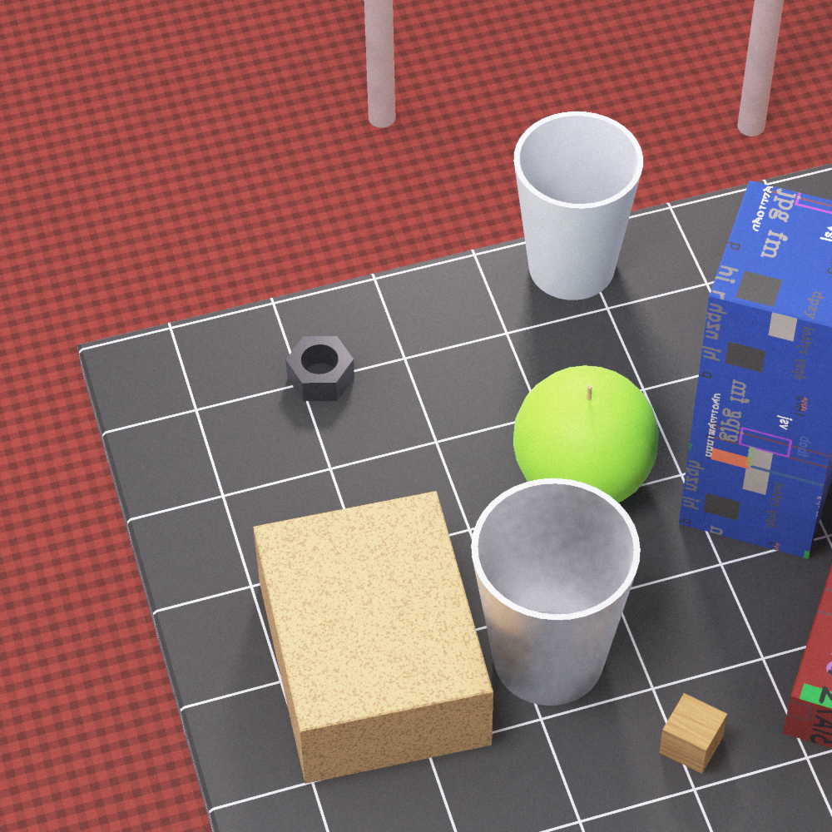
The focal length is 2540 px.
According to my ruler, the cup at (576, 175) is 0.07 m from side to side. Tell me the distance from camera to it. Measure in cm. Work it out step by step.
Actual span ≈ 7.0 cm (from the question)
Endpoints: (518, 190), (628, 219)
Apparent span = √((628 − 518)² + (219 − 190)²) = 114 px
Depth = focal length × actual span ÷ apparent span = 2540 × 7.0 ÷ 114 = 156.0 cm
